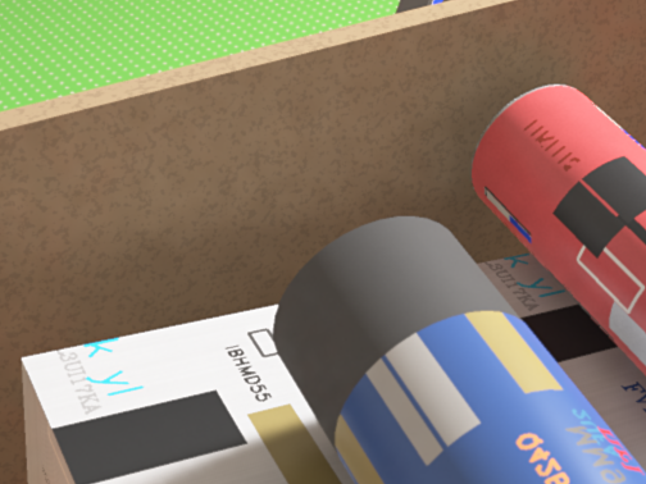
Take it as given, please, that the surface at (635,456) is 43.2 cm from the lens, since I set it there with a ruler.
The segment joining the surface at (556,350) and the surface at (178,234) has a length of 15.8 cm.
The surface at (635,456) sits 43.2 cm from the camera.
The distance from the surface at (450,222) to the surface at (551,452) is 25.4 cm.
